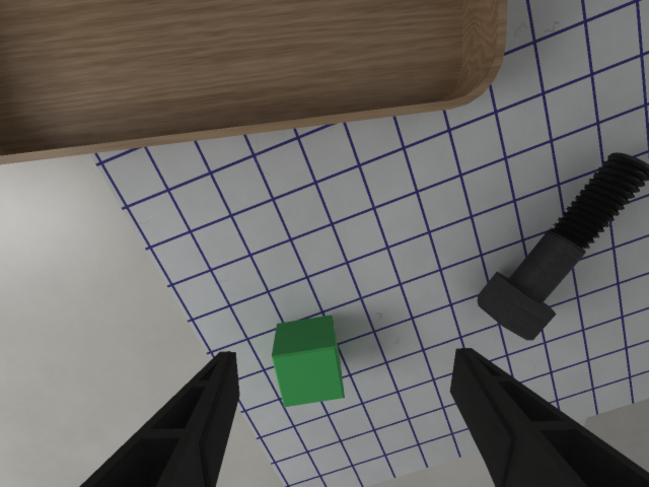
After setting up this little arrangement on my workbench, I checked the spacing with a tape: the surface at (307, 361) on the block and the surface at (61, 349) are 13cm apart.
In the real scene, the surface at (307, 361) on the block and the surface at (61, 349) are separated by 13cm, point to point.
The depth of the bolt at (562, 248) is 15cm.
